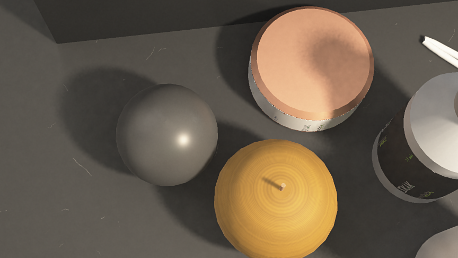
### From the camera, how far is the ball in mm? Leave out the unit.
378

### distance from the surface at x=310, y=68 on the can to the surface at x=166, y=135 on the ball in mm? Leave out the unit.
114

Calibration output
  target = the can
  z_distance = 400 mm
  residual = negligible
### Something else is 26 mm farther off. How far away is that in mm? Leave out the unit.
426

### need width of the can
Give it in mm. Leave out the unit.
78

